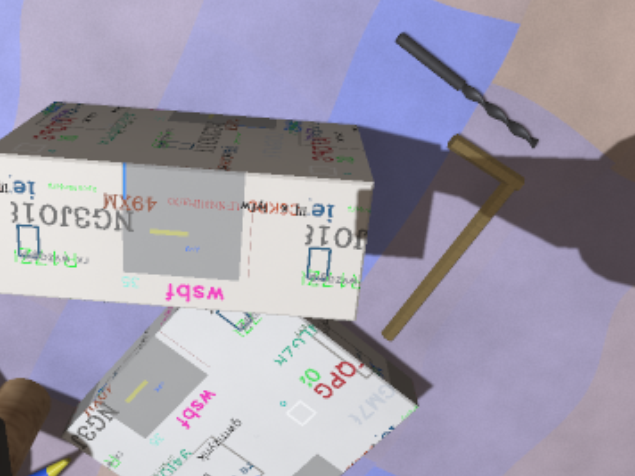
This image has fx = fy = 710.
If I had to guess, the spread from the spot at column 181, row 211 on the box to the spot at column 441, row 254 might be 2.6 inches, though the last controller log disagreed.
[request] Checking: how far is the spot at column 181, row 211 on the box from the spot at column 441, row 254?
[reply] 4.7 inches.
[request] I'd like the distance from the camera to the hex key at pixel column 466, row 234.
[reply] 10.8 inches.
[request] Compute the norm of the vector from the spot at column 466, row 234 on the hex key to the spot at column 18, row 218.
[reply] 6.3 inches.
